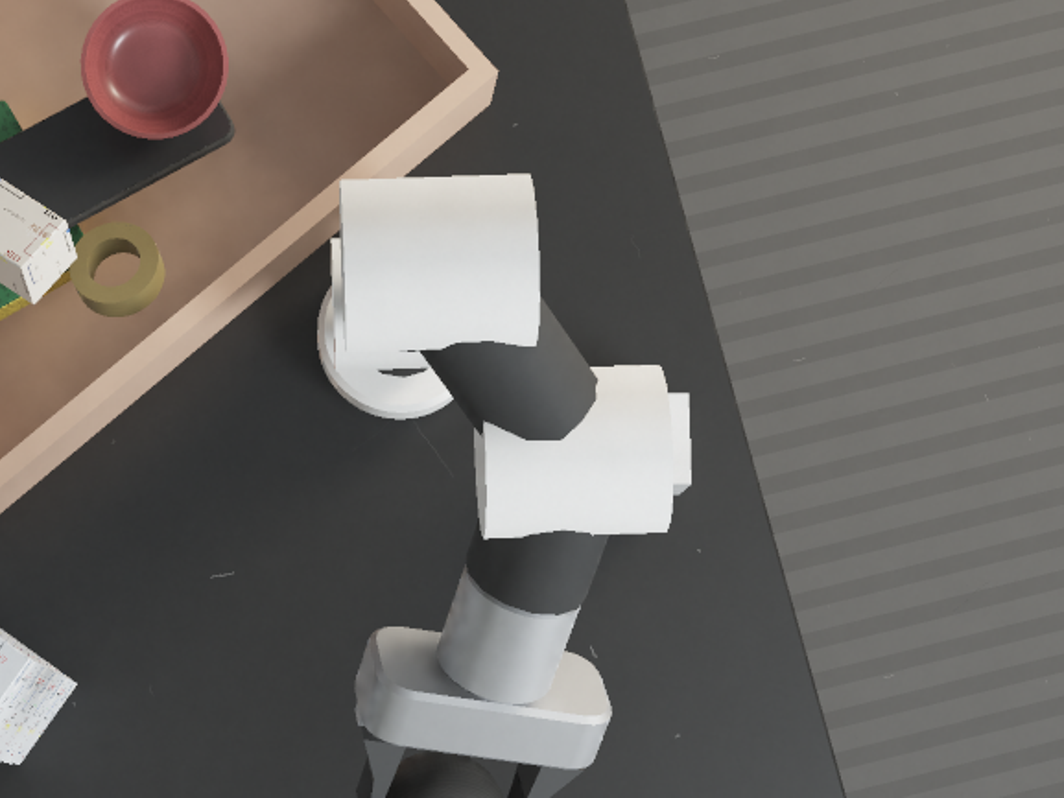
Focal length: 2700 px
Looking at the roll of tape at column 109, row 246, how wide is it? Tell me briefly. Approximately 5 centimeters.
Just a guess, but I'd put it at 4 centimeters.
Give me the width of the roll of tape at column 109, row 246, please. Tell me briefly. Close to 5 centimeters.
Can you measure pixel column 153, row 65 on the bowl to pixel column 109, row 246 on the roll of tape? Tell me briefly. About 11 centimeters.
